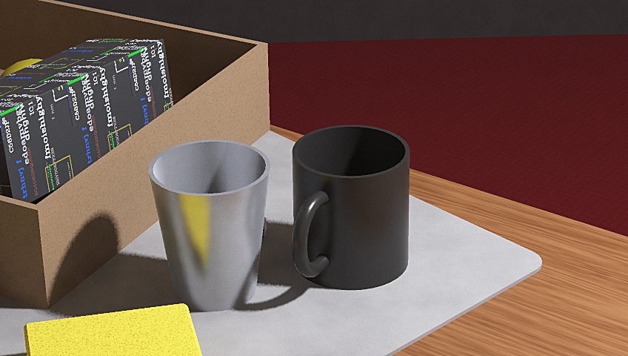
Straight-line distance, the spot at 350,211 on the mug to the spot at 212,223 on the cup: 9.5 centimeters.
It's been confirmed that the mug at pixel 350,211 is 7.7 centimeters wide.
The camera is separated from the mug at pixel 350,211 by 110.5 centimeters.
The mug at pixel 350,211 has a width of 7.7 centimeters.
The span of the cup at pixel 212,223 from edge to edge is 6.7 centimeters.
